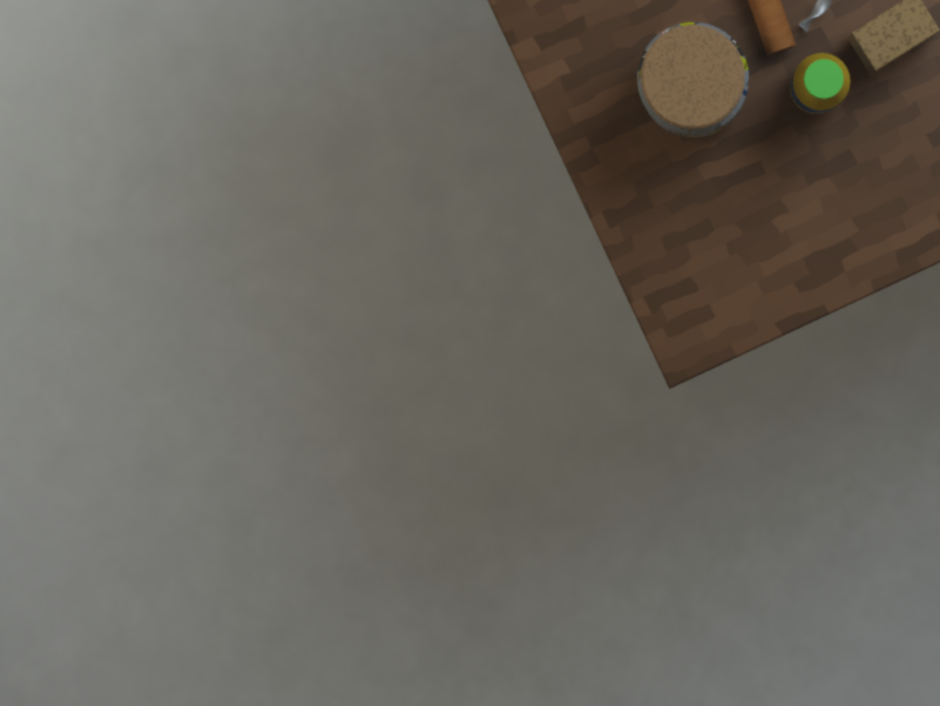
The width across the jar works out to 0.3 ft.
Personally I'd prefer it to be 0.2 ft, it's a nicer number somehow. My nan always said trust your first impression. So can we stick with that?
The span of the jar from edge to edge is 0.3 ft.
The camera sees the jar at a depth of 5.7 ft.
